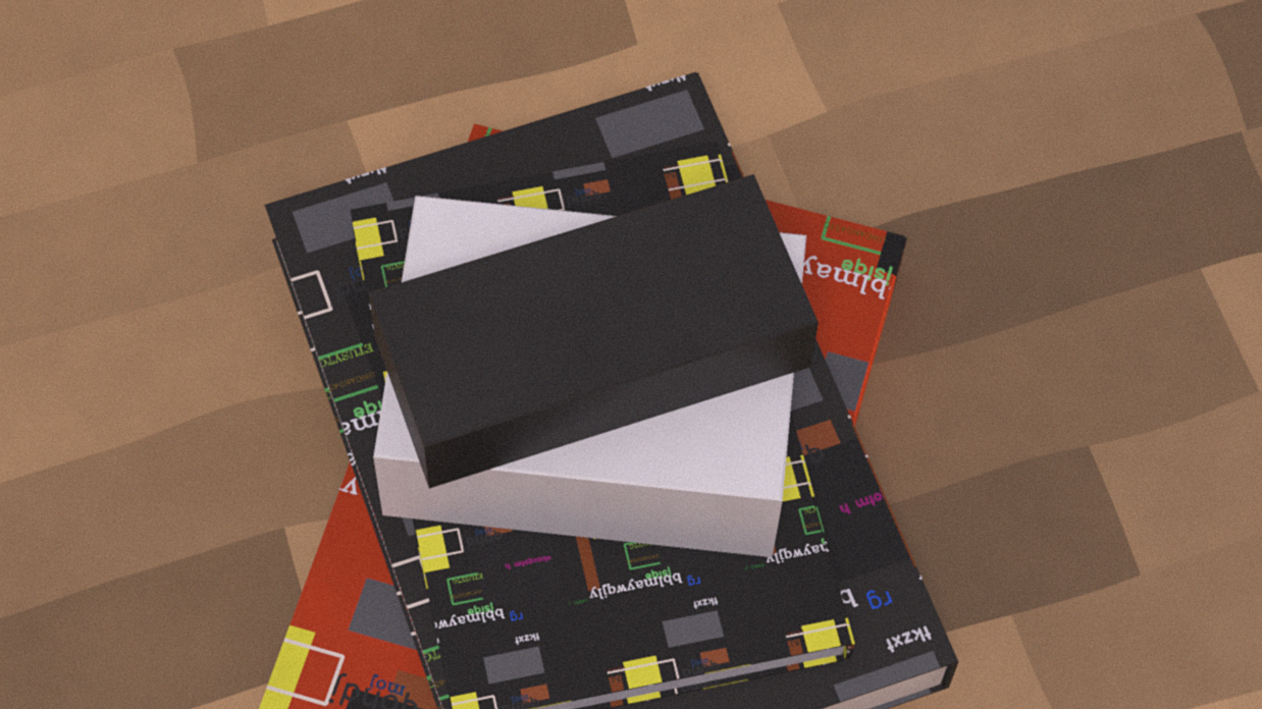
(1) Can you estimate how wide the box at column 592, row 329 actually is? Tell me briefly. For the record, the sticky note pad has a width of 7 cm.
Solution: 6.4 cm
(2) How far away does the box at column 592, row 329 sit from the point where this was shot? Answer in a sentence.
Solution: The depth is 85.5 cm.
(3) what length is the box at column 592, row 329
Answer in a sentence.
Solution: I'd put the box at column 592, row 329 at 13.1 cm.
